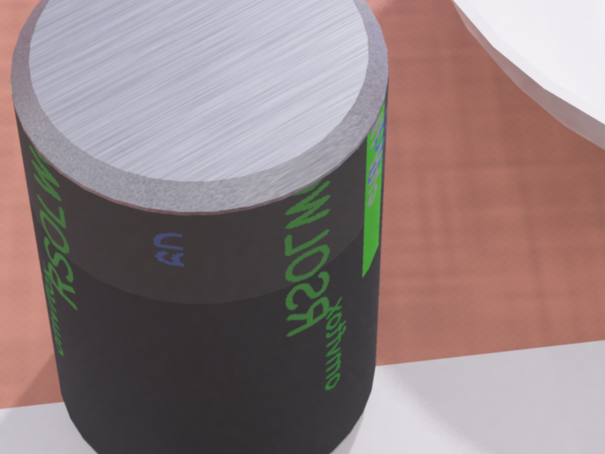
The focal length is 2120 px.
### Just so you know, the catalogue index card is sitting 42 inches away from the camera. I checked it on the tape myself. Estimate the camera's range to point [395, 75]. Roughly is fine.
22 inches

